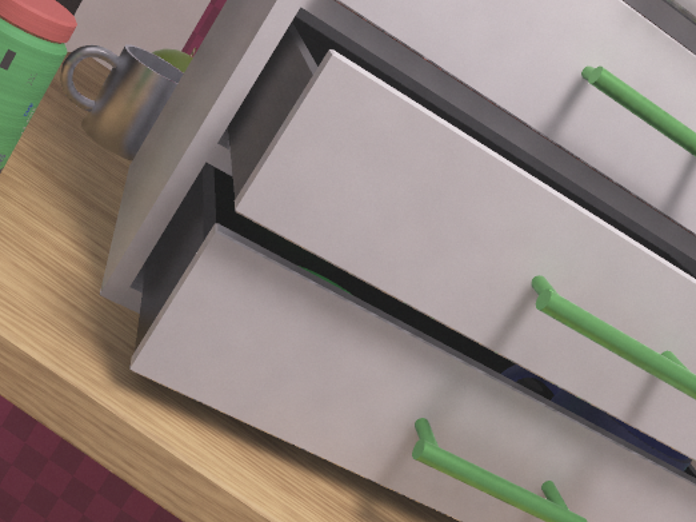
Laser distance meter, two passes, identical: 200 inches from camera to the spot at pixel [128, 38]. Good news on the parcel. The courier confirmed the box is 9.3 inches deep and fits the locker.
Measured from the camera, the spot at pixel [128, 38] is 200 inches away.
